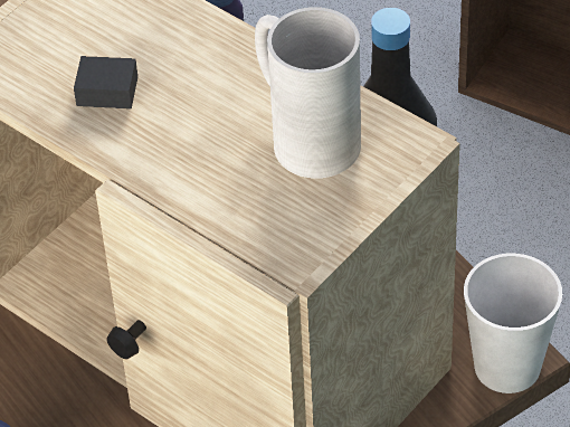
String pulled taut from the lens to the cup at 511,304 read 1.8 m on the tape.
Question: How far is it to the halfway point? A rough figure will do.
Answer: That would be 0.9 m.

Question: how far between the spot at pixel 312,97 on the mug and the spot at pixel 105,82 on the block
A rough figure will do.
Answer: It comes to 0.2 m.

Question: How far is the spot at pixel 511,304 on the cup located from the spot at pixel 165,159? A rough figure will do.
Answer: It comes to 0.4 m.

